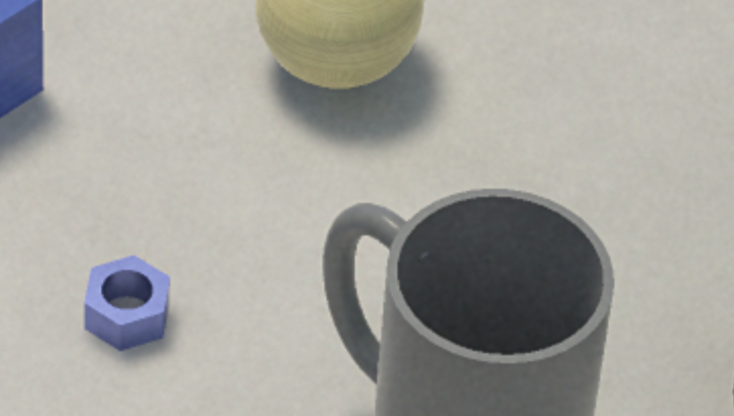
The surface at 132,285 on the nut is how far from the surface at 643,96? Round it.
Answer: Around 8 inches
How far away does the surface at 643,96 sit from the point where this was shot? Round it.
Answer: Around 54 inches
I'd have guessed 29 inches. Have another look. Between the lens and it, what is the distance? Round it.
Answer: Around 54 inches
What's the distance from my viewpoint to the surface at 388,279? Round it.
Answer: Around 46 inches
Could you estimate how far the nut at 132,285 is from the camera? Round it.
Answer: Around 51 inches
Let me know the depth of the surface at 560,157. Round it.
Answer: Around 53 inches
